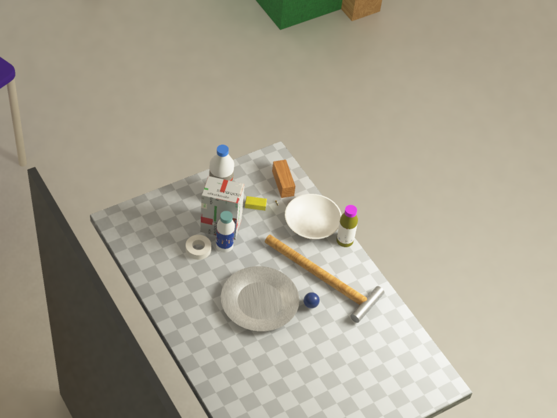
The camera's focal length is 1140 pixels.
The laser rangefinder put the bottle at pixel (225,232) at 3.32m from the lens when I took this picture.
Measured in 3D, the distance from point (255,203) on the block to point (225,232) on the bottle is 0.21m.
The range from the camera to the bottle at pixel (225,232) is 3.32m.
